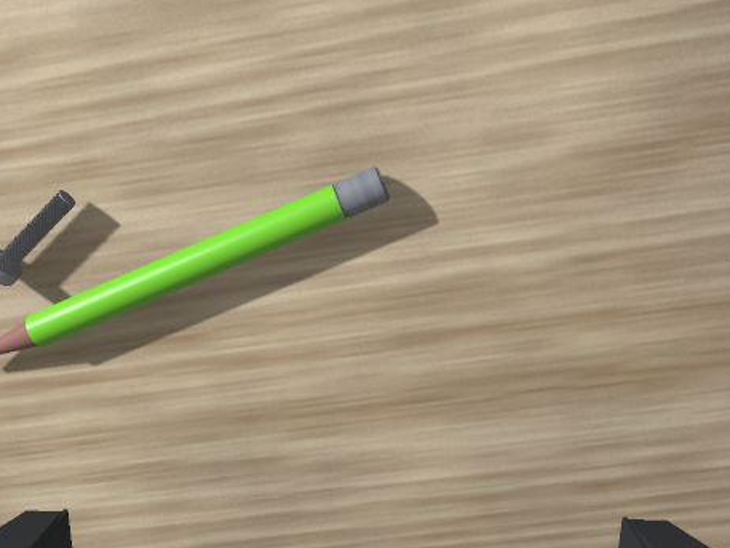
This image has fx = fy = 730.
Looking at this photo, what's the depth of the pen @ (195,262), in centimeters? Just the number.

20.4

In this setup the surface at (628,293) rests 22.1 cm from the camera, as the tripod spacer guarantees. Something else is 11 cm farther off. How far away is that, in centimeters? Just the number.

33.1

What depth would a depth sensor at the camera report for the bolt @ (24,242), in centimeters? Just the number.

20.2

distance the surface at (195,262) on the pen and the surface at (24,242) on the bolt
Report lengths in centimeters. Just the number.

4.9

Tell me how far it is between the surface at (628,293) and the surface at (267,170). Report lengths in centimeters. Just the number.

11.2

